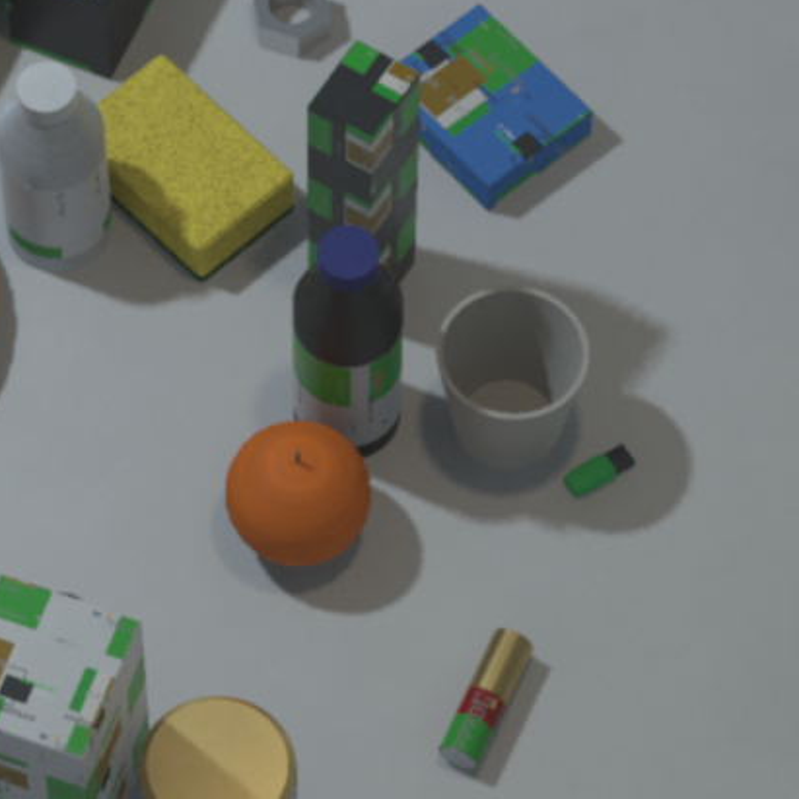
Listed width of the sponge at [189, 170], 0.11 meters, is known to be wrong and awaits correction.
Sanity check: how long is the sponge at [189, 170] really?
0.11 meters
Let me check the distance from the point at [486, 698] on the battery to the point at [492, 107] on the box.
0.34 meters
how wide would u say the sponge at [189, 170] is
0.08 meters
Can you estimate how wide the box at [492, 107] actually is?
0.09 meters
